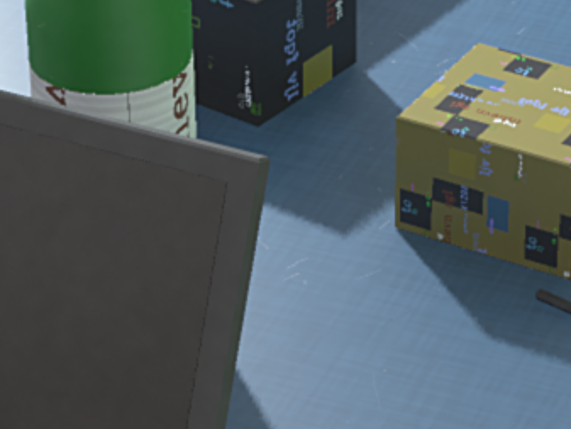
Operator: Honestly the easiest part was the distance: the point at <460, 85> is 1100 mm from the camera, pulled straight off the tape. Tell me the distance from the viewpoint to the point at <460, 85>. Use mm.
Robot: 1100 mm
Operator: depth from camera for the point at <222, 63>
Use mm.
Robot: approx. 1174 mm
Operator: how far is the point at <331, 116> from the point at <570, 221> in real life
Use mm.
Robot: approx. 163 mm
